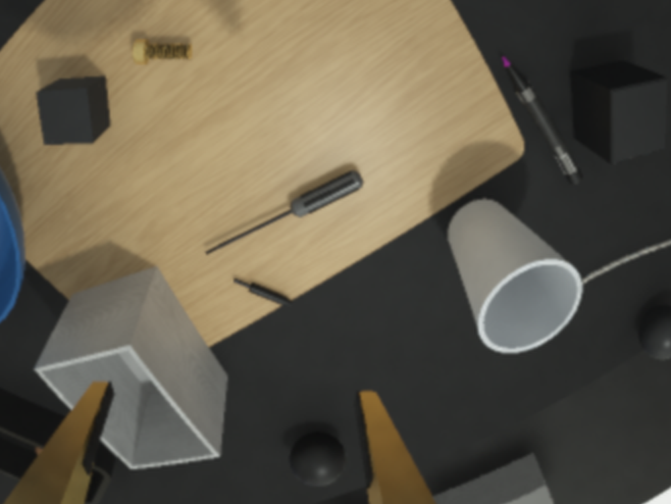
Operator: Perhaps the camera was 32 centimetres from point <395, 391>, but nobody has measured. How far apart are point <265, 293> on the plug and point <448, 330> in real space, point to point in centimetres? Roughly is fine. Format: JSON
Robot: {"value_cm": 17}
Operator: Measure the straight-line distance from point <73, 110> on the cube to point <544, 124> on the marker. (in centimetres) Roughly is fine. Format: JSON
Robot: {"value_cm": 30}
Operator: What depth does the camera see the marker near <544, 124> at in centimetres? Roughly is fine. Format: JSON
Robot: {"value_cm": 30}
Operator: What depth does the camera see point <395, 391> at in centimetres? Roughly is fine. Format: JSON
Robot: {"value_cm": 44}
